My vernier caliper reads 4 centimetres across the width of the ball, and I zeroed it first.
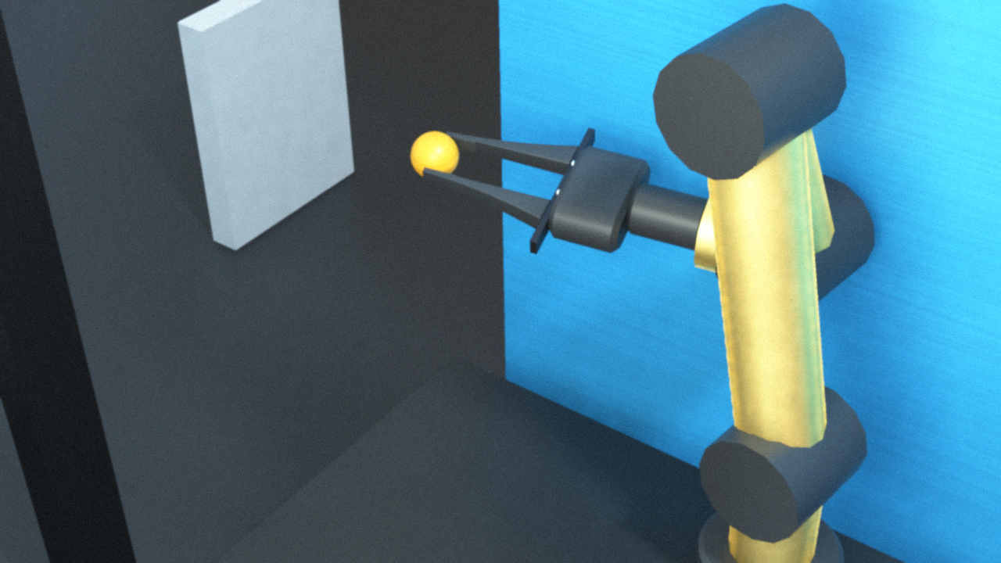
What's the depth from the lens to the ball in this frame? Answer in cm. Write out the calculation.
True size ≈ 4.0 cm (your figure)
Edge pixels: (410, 155), (458, 150)
Size in the image = √((458 − 410)² + (155 − 150)²) = 48 px
Focal length ≈ 1410 px
Depth = focal length × true size / size in the image = 1410 × 4.0 / 48 = 117.5 cm
